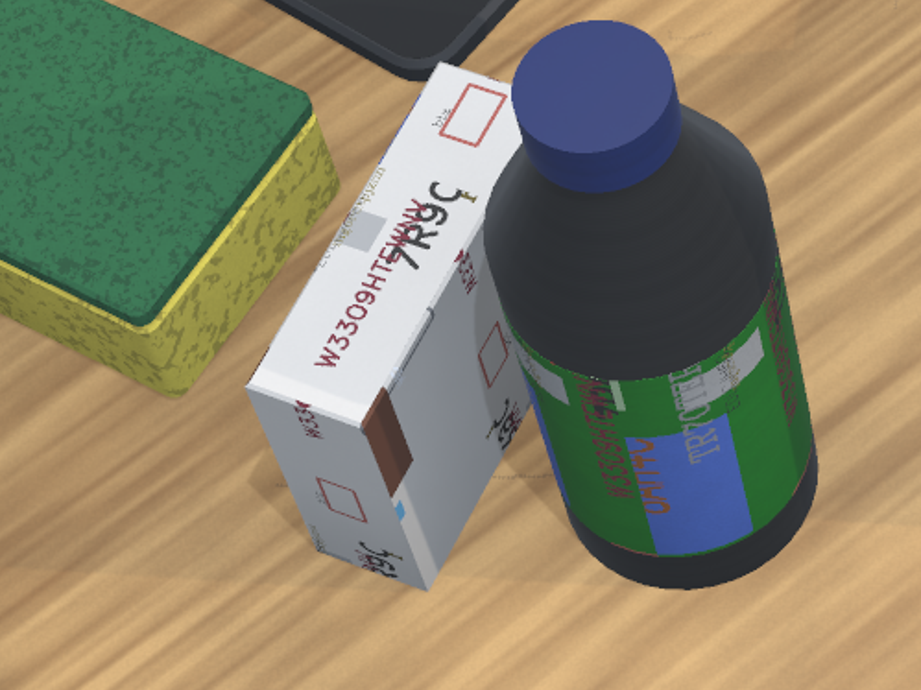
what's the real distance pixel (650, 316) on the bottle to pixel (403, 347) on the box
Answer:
67 mm
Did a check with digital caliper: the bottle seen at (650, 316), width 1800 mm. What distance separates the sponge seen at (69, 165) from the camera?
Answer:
798 mm
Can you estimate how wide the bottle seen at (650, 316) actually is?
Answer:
I think there's been a mix-up: it looks like 54 mm, not 1800 mm.
